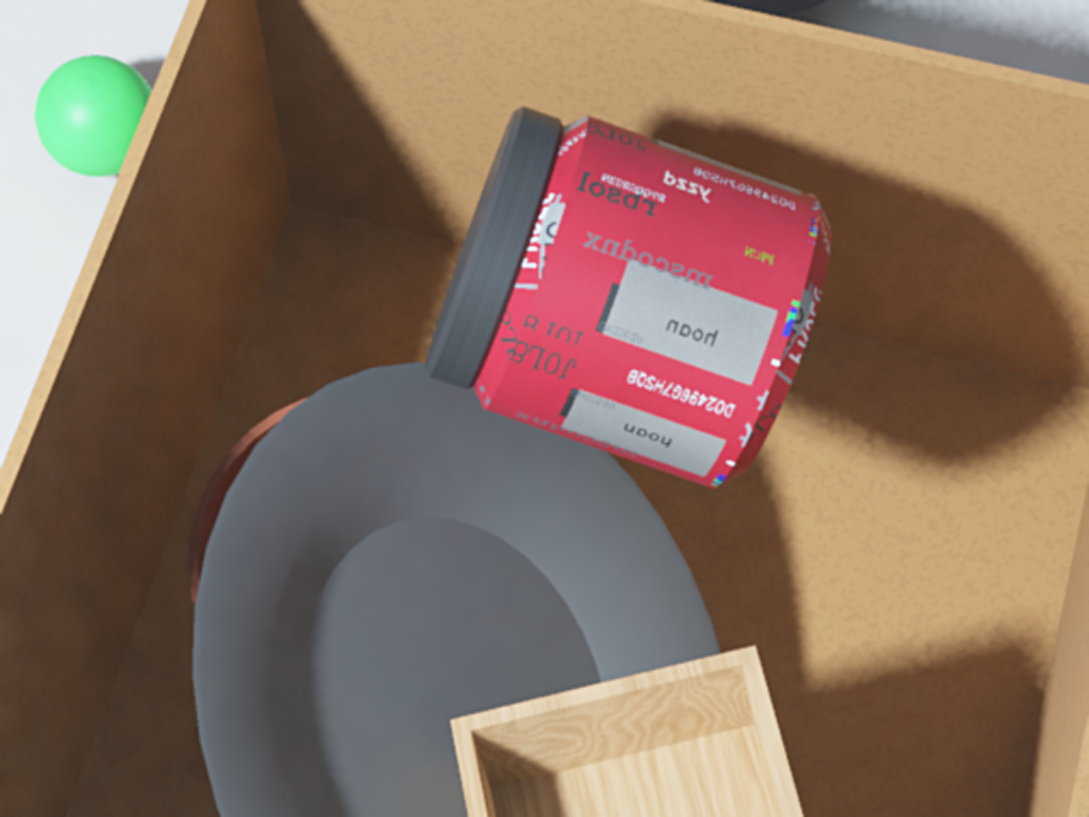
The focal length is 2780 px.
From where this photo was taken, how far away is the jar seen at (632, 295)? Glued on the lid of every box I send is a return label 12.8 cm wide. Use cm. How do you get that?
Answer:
Actual size: about 9.6 cm
Edge pixels: (467, 238), (801, 355)
Size in the image = sqrt((801 - 467)^2 + (355 - 238)^2) = 354 px
Distance from the camera = focal length * actual size / size in the image = 2780 * 9.6 / 354 = 75.4 cm
